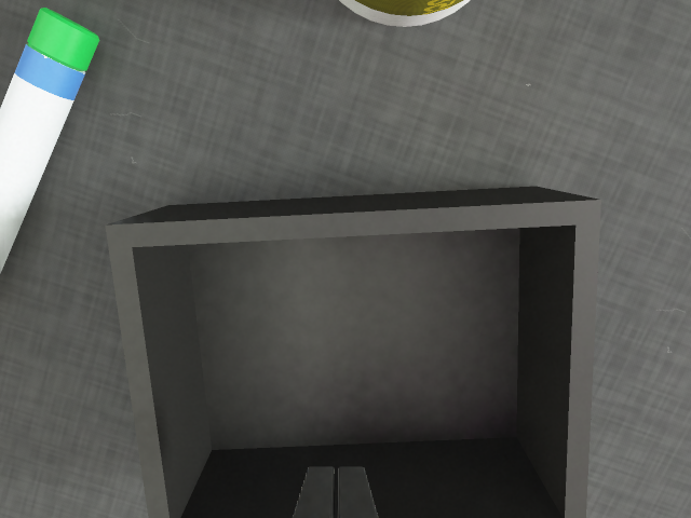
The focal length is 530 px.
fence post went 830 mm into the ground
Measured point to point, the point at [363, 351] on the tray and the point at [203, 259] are 67 mm apart.
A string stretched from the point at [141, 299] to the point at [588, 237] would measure 122 mm.
